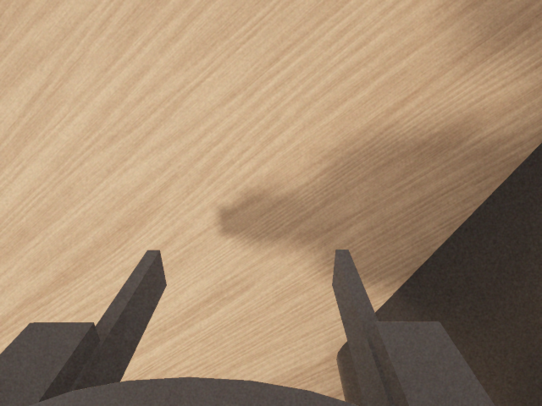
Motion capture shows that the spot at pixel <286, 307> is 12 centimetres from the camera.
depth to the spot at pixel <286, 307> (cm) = 12
